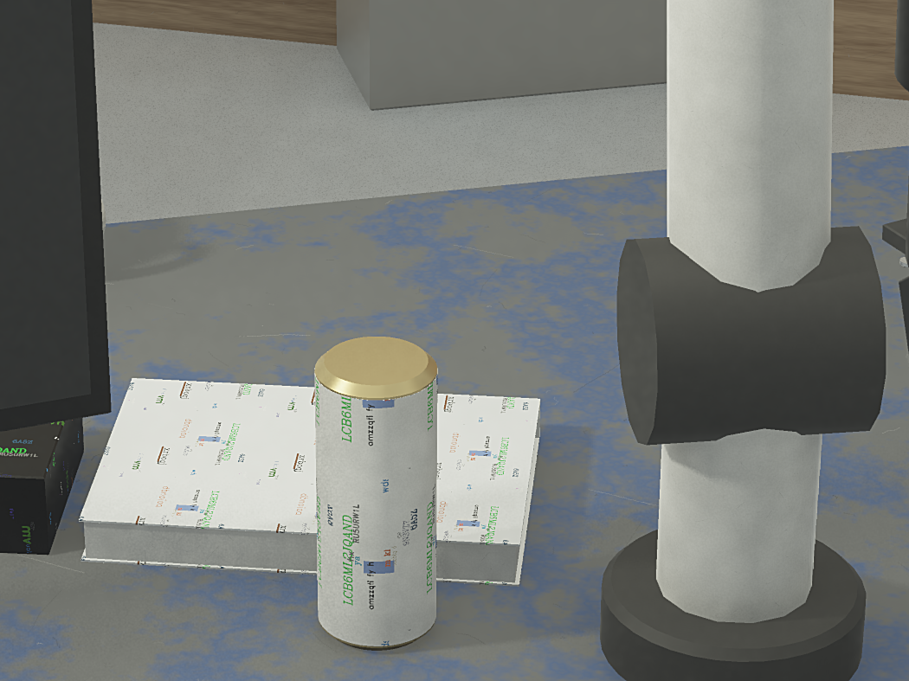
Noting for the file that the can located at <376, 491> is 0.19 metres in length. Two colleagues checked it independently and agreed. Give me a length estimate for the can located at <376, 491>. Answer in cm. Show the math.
True size = 19.0 cm (your figure)
Answer: 19.0 cm
